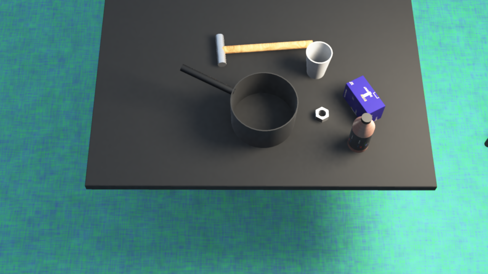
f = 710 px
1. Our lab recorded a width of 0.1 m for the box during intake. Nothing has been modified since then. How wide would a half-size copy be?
0.05 m.
